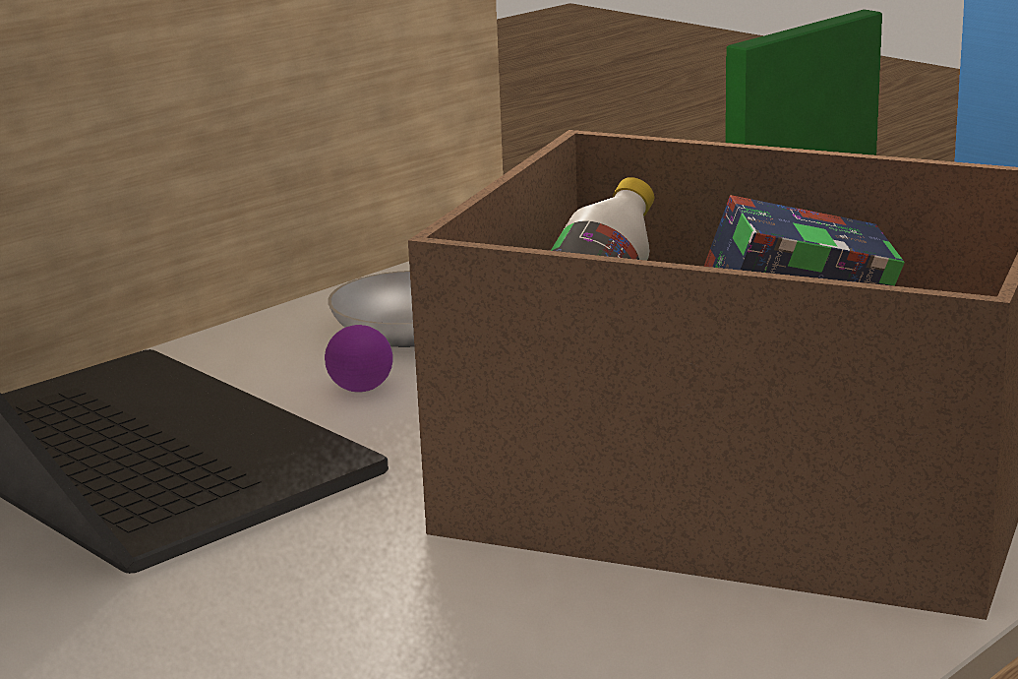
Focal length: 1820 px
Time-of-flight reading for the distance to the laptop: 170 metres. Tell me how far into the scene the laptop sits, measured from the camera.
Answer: Roughly 1.38 metres. The 170 metres figure must have the wrong number or unit.
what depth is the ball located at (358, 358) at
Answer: 1.5 metres
